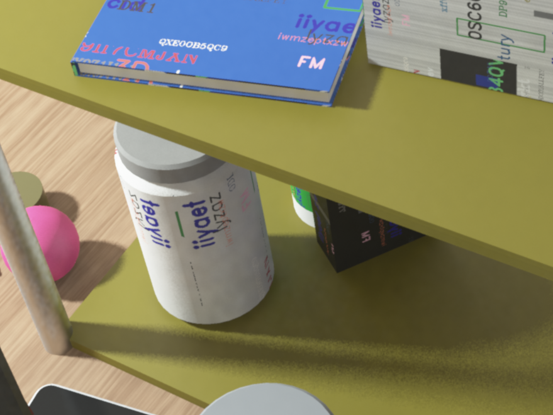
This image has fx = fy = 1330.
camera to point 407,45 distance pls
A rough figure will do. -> 59 cm
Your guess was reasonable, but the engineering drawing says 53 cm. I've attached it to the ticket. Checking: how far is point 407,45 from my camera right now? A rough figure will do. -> 53 cm
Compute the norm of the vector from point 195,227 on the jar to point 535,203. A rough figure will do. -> 23 cm
